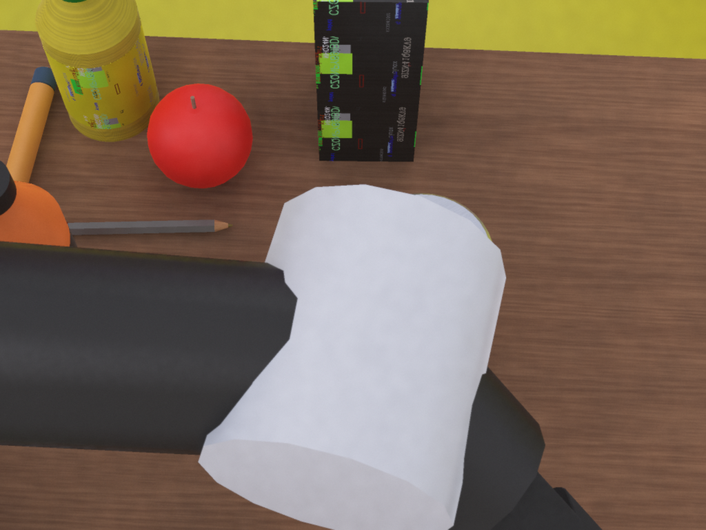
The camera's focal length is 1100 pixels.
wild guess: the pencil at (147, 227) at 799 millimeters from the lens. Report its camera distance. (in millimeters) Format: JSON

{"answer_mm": 709}

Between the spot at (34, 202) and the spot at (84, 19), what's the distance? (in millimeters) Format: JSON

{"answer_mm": 142}

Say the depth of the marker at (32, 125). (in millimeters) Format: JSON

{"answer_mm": 738}

